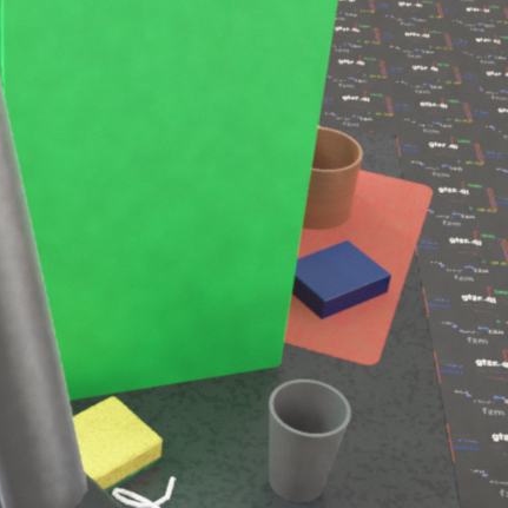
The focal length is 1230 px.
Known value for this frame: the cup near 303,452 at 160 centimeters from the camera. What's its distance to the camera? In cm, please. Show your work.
Distance from the camera ≈ 160.0 cm (from the question)
Answer: 160.0 cm
